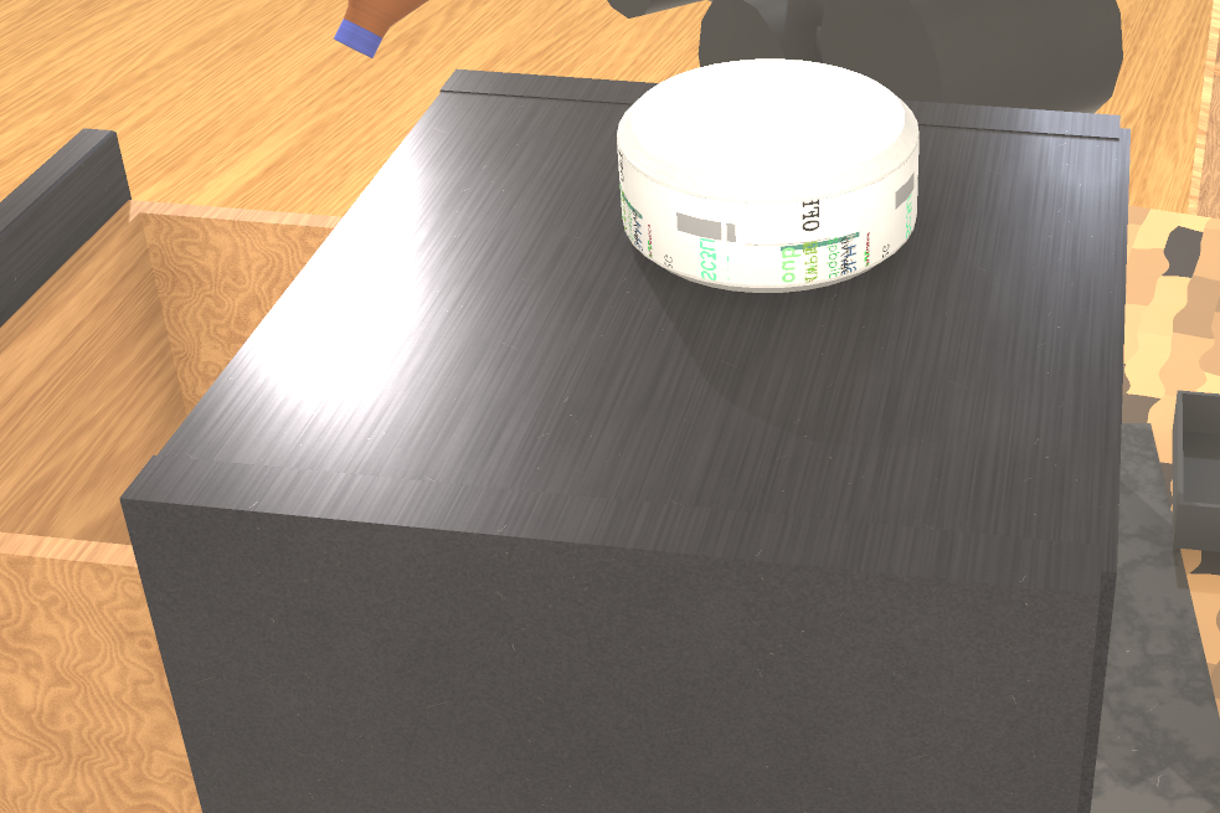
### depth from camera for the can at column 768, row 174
48.1 centimetres

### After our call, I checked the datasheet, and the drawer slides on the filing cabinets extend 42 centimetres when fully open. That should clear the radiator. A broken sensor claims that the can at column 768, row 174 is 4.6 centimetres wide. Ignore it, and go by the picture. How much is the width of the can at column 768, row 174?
8.2 centimetres

